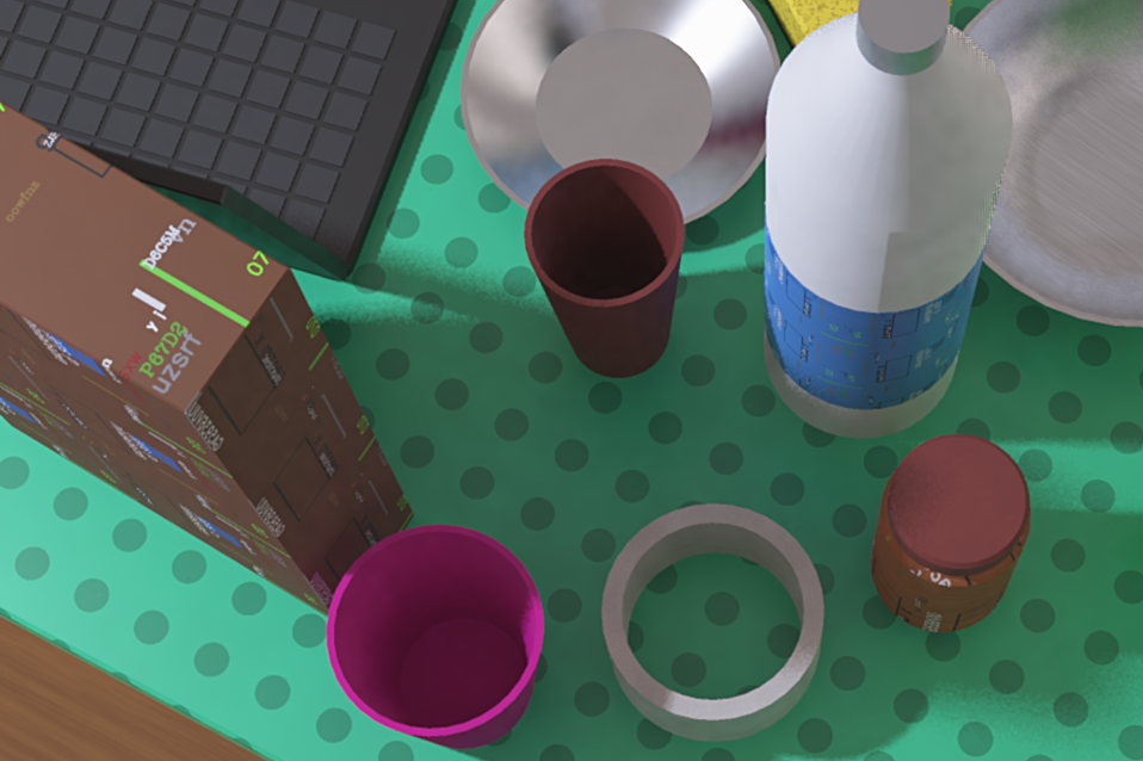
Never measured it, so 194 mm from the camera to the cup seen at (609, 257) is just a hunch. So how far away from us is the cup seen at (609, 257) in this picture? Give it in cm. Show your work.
Physical size: about 6.4 cm
Edges: (548, 297), (684, 231)
Size in pixels = sqrt((684 - 548)^2 + (297 - 231)^2) = 151 px
Focal length: about 2300 px
Depth = focal length * physical size / size in pixels = 2300 * 6.4 / 151 = 97.5 cm
